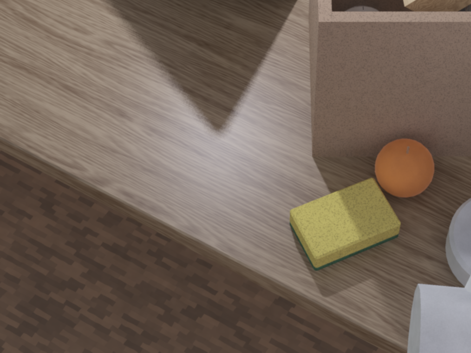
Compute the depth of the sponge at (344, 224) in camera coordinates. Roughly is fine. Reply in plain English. The camera is 106 cm from the sponge at (344, 224).
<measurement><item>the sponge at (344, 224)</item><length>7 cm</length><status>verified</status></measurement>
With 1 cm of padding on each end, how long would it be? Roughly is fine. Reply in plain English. That would be 9 cm.
